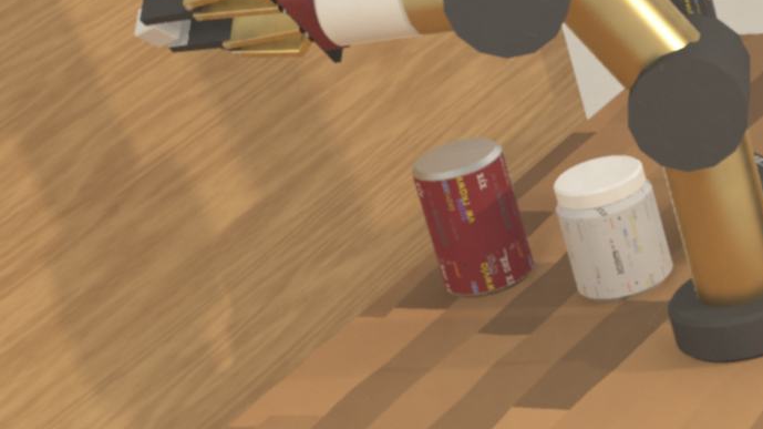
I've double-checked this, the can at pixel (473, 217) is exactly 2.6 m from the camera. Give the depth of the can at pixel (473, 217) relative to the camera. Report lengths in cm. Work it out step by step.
Depth = 260.0 cm (from the question)
There's nothing to calculate: the depth is 260.0 cm.
